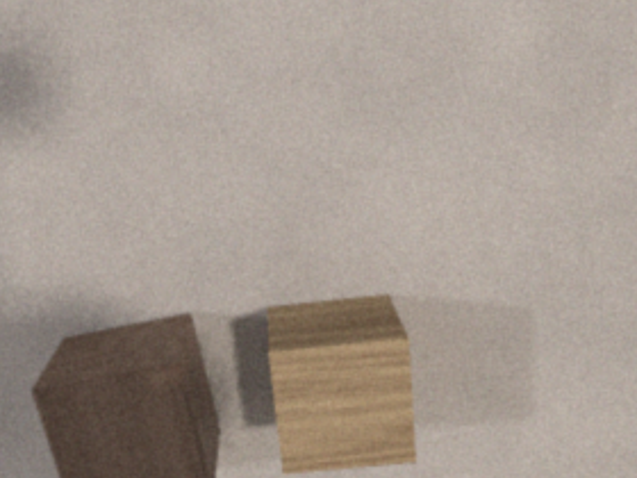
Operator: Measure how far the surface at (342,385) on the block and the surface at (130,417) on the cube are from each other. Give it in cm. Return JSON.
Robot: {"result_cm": 6.3}
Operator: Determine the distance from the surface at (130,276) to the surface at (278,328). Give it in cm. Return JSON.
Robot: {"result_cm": 5.5}
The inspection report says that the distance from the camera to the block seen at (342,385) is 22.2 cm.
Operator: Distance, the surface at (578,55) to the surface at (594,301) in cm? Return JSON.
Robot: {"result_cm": 7.3}
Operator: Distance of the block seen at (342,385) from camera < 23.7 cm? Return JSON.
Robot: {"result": true}
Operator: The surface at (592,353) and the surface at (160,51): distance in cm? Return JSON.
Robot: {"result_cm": 15.9}
